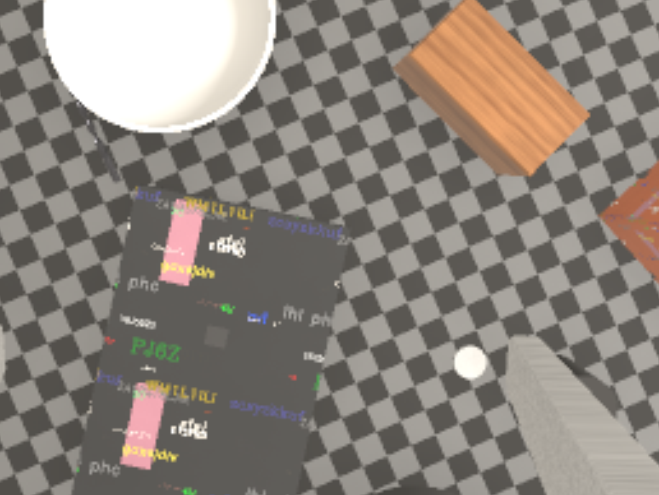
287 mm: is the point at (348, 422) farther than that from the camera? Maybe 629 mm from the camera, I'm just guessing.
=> yes
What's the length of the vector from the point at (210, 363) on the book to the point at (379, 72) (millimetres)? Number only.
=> 195
